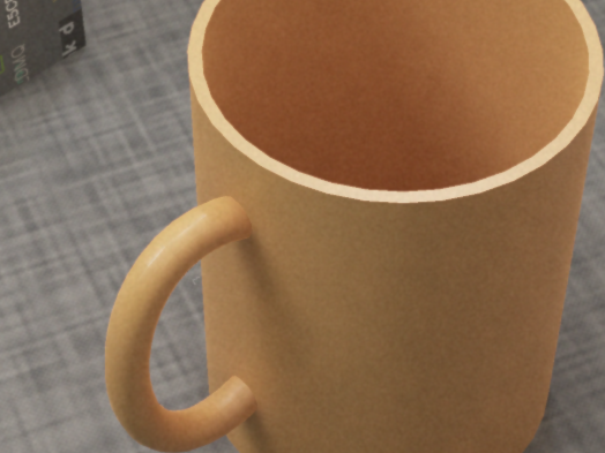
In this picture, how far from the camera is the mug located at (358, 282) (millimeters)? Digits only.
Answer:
383
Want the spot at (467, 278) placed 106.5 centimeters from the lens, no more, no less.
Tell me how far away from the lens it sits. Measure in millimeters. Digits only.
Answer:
384
